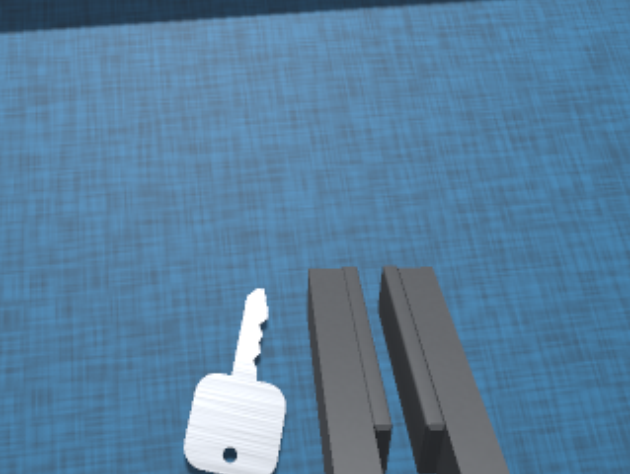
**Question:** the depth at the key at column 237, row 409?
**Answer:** 193 mm

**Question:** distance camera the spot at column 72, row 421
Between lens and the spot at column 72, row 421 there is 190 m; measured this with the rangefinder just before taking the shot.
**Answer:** 190 m can't be right. It looks like about 189 mm.

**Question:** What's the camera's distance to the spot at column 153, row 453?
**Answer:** 190 mm

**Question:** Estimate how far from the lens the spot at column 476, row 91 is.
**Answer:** 241 mm

